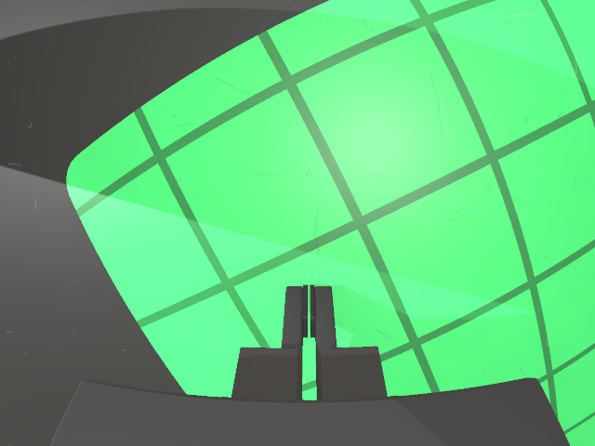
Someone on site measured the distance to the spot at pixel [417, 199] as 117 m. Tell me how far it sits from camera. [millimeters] It looks closer to 117 millimetres, so I'd double-check that 117 m.
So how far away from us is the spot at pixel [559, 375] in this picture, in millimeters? 127 millimetres
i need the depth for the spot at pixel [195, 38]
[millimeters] 112 millimetres
